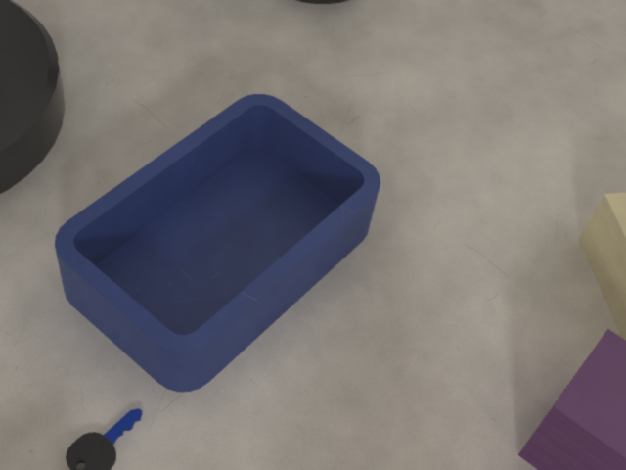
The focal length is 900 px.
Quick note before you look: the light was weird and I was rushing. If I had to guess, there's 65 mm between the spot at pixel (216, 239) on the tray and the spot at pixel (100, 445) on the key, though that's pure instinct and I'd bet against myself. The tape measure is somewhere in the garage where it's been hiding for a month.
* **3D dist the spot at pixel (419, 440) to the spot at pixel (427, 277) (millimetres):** 85
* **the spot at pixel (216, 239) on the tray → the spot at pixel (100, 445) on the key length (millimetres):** 115
